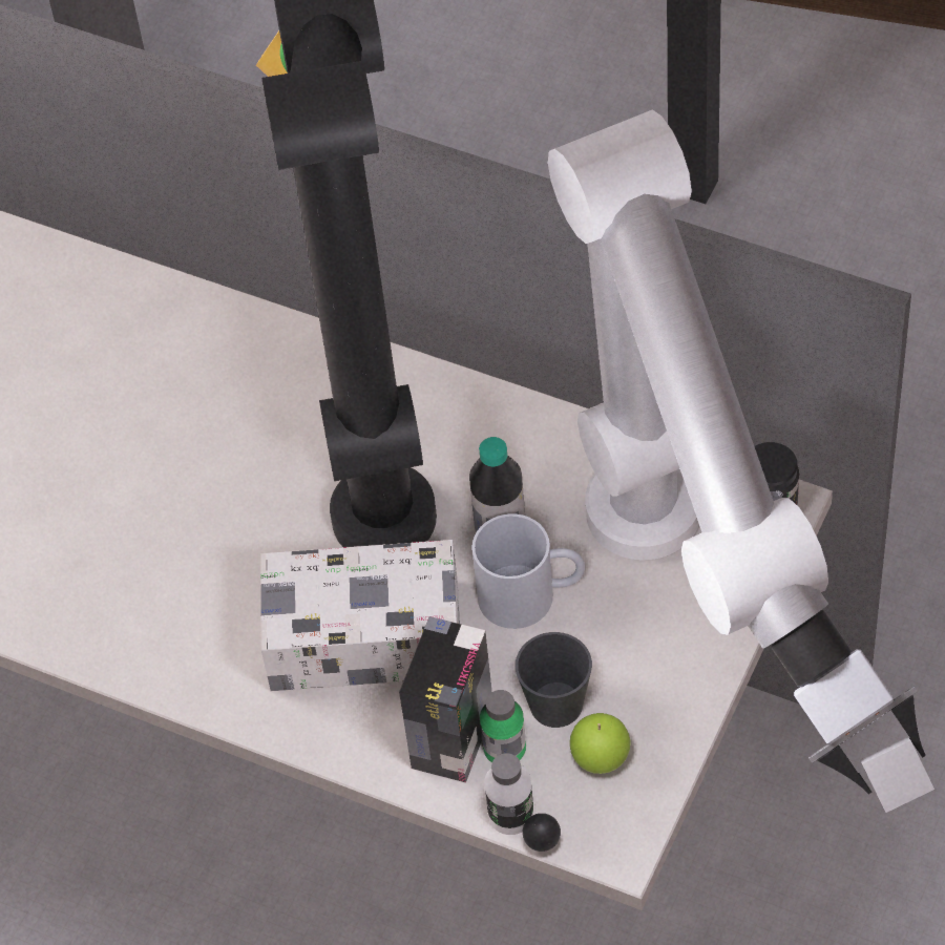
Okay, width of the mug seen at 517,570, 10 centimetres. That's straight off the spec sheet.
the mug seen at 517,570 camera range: 281 centimetres.
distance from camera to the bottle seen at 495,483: 273 centimetres.
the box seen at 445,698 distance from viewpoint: 257 centimetres.
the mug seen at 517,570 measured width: 10 centimetres.
